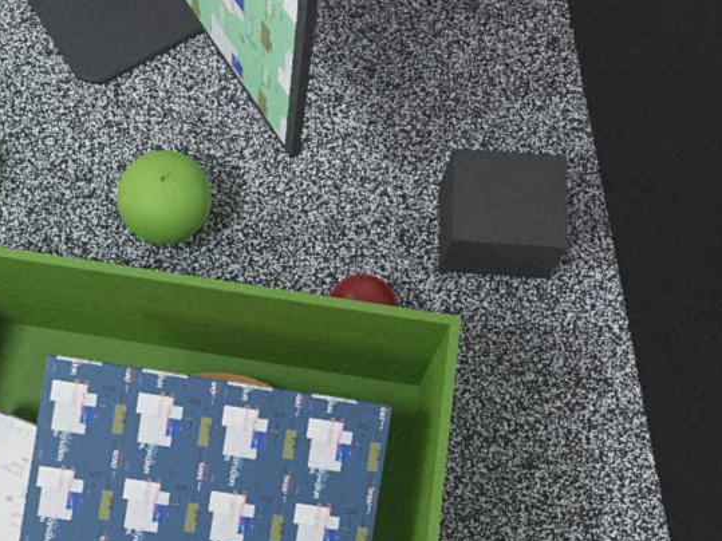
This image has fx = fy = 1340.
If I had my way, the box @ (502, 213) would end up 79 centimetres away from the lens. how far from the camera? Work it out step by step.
Actual size ≈ 9.8 cm
Edge pixels: (439, 209), (566, 217)
Size in pixels = √((566 − 439)² + (217 − 209)²) = 127 px
Distance from the camera = focal length × actual size ÷ size in pixels = 1340 × 9.8 ÷ 127 = 103.4 cm
